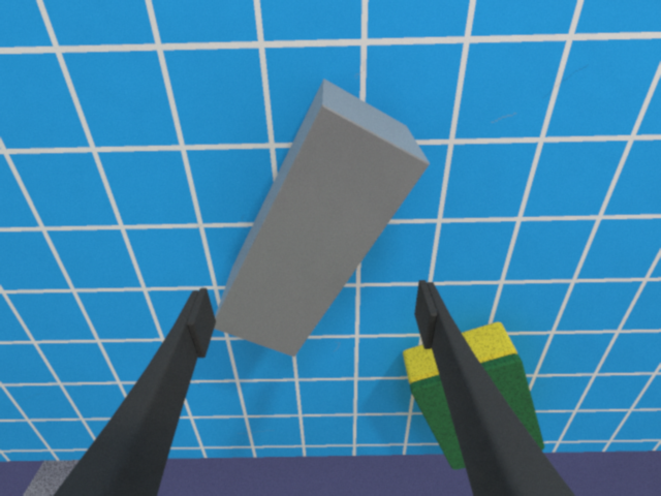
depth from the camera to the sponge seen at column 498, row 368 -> Approx. 8 inches
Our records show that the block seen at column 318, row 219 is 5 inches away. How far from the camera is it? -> 5 inches
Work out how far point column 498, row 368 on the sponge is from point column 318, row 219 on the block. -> Approx. 5 inches
